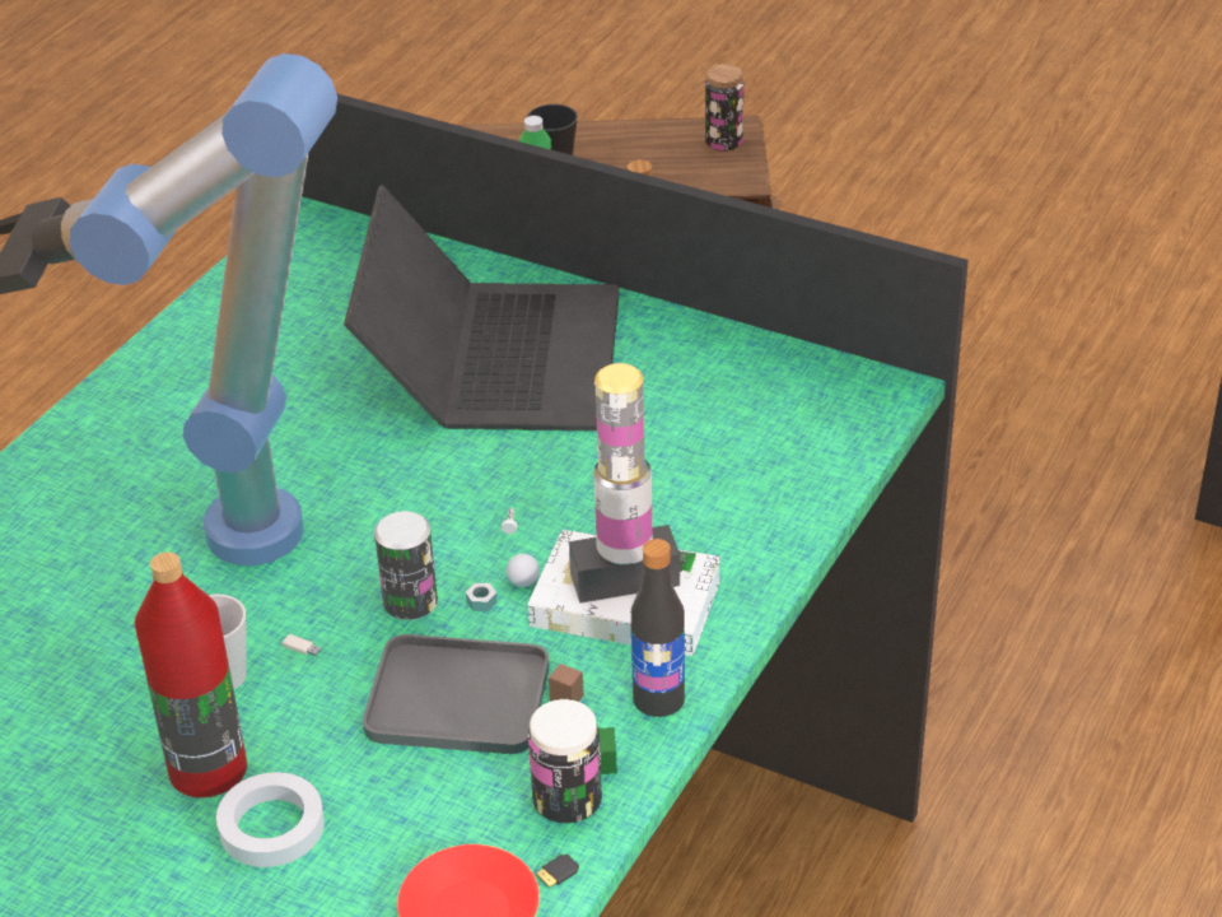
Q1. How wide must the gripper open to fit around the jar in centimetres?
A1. 8

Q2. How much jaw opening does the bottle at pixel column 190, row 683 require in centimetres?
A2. 8

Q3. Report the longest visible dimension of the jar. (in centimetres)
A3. 14

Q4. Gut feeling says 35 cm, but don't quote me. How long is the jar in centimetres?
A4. 14

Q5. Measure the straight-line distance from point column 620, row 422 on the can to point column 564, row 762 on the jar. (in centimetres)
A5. 38

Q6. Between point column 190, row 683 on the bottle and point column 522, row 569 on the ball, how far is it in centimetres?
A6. 48

